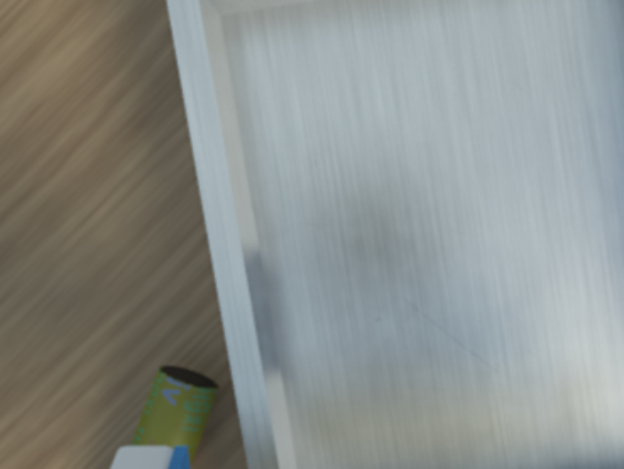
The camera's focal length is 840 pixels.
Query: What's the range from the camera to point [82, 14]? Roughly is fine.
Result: 20 centimeters
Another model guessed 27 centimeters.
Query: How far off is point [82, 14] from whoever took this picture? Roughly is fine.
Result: 20 centimeters
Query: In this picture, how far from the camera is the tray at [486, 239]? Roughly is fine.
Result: 19 centimeters
